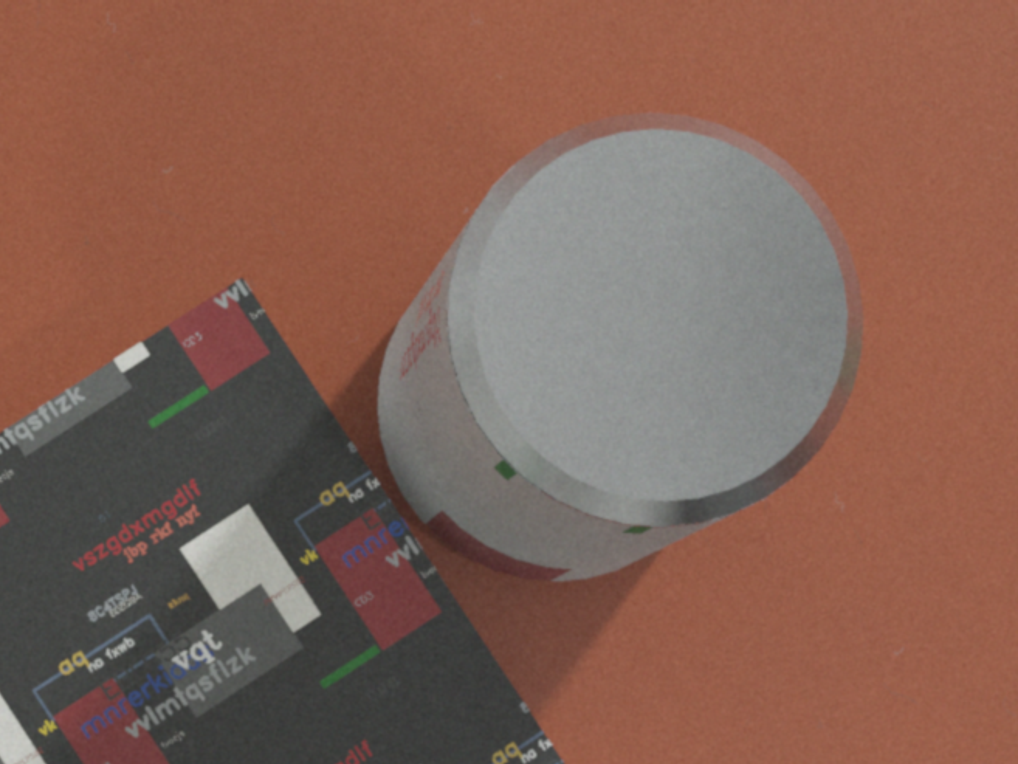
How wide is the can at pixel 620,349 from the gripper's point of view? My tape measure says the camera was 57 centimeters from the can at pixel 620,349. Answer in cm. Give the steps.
Depth: about 57.0 cm (from the question)
Endpoints: (520, 160), (703, 527)
Apparent span = sqrt((703 - 520)^2 + (527 - 160)^2) = 410 px
Focal length: about 2880 px
Real span = depth * apparent span / focal length = 57.0 * 410 / 2880 = 8.1 cm
